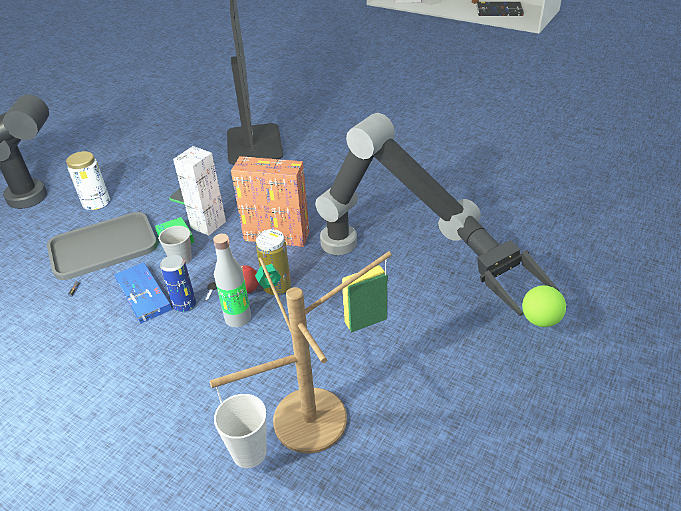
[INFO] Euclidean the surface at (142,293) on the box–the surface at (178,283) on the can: 5 inches
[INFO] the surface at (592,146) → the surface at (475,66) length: 25 inches
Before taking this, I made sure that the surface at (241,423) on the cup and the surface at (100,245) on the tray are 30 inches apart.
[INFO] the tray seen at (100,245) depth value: 62 inches
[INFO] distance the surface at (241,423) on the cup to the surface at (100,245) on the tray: 30 inches
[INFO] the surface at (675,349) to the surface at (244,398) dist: 35 inches
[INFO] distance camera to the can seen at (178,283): 53 inches
